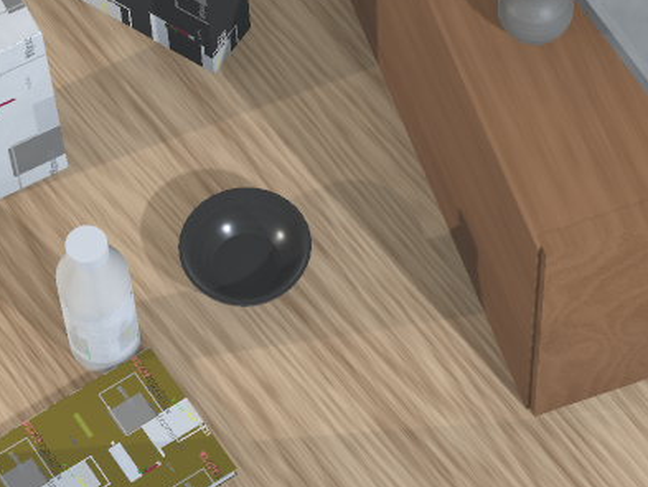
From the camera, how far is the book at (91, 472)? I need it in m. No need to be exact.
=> Around 2.3 m.
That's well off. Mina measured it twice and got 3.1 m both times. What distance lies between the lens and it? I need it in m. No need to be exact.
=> 3.1 m.
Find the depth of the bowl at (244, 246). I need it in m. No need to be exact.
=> Around 3.2 m.
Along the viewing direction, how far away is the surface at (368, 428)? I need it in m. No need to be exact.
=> Around 3.1 m.
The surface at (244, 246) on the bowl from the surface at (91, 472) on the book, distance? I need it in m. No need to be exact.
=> Around 0.3 m.
